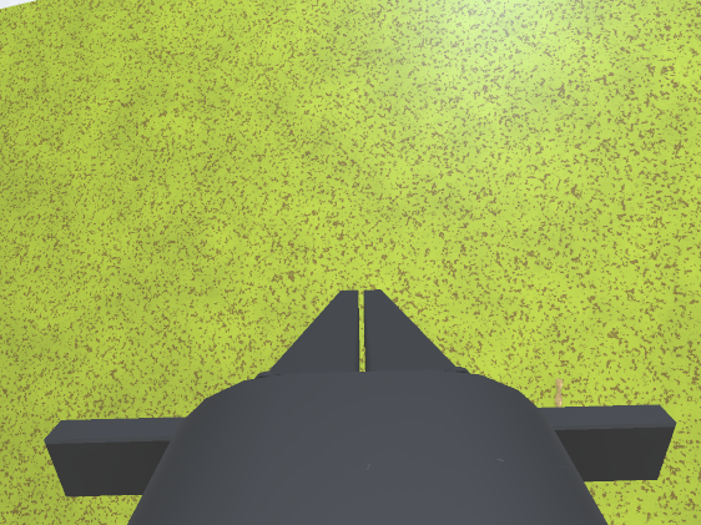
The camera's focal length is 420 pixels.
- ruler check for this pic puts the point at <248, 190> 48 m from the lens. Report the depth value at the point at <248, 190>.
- It looks closer to 48.2 centimetres, so I'd double-check that 48 m.
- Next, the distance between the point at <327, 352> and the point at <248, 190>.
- 41.9 centimetres
